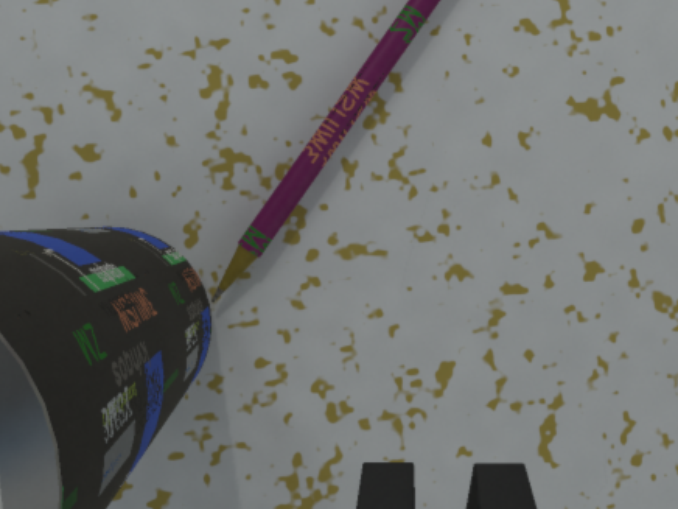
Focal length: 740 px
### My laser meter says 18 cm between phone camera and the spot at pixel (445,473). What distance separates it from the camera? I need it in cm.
18 centimetres

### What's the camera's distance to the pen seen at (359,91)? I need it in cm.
Around 16.8 centimetres

